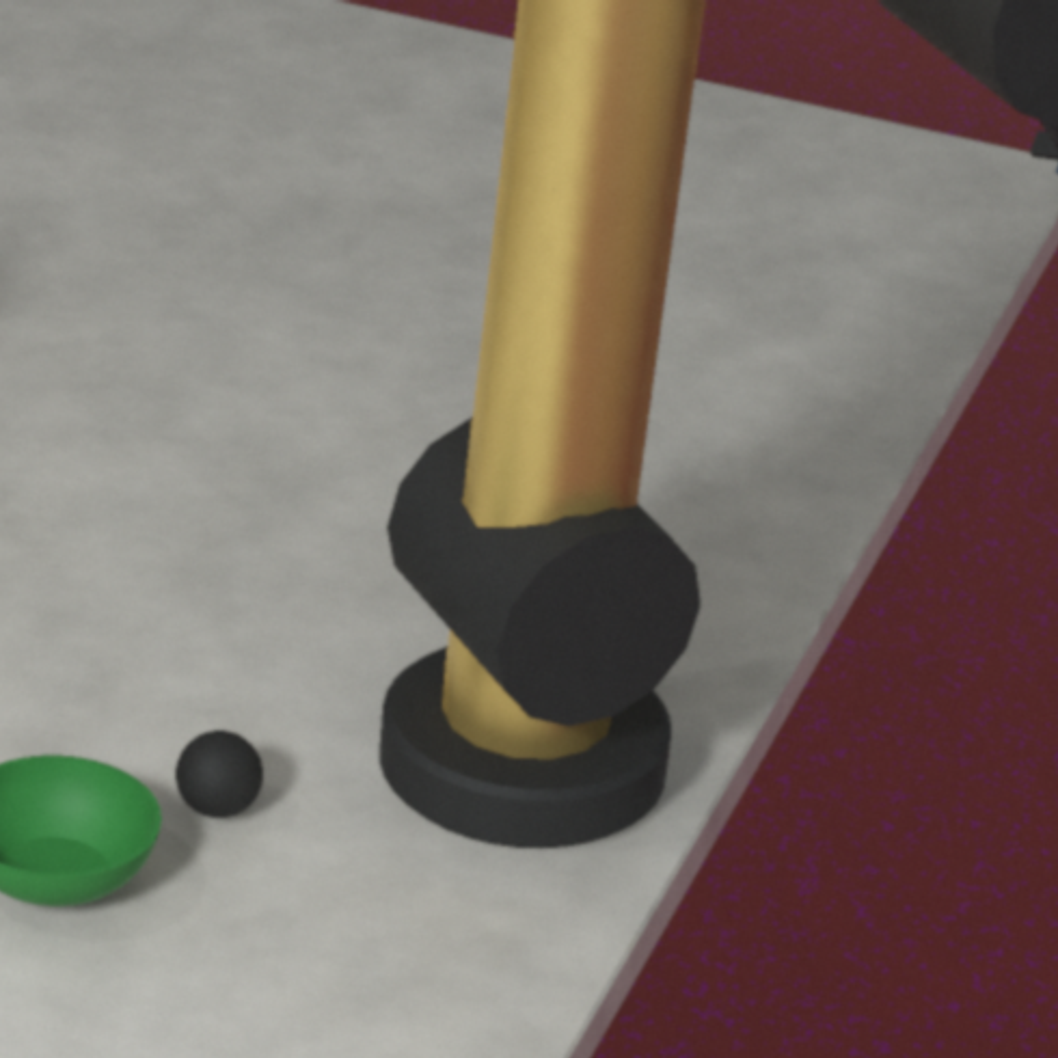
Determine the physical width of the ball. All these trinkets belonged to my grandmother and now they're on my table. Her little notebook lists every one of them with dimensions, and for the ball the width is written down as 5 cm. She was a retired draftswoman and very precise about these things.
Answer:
5 cm
